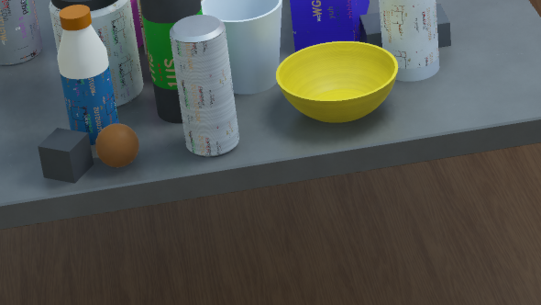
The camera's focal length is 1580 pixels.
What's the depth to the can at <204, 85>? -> ~1.5 m
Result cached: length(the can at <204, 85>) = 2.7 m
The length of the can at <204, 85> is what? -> That 2.7 m doesn't fit this picture. I'd estimate 0.14 m.
